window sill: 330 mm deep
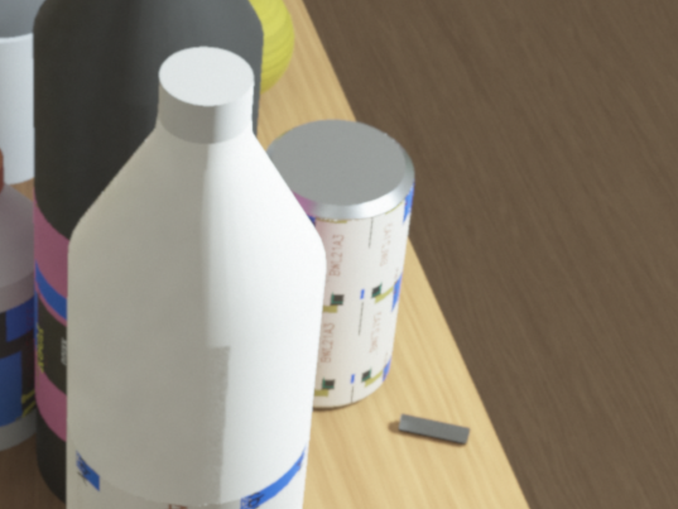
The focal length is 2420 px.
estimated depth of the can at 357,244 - 1035 mm.
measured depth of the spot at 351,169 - 1042 mm.
